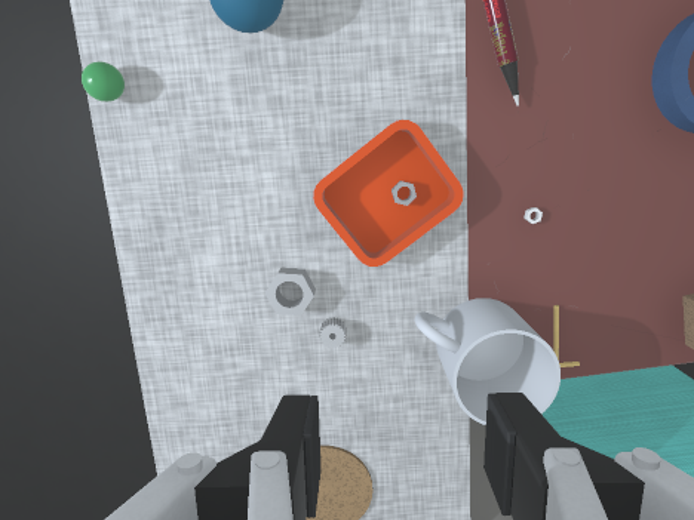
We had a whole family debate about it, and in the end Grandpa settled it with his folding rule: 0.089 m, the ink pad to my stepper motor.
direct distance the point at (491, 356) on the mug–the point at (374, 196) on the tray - 0.192 m
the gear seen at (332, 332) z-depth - 0.414 m
